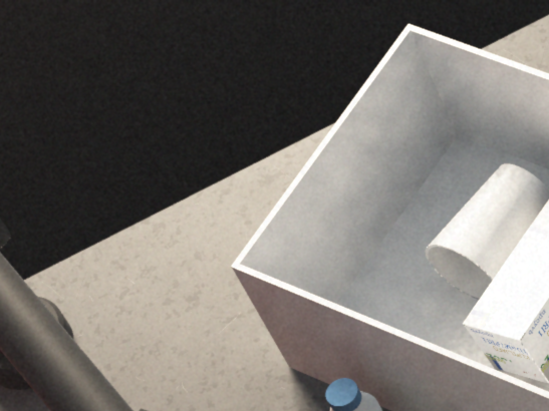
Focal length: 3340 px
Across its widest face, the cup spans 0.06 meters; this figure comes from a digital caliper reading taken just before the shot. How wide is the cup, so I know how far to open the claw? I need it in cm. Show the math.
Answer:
True size = 6.0 cm (given)
No estimate is needed, so the answer is 6.0 cm.
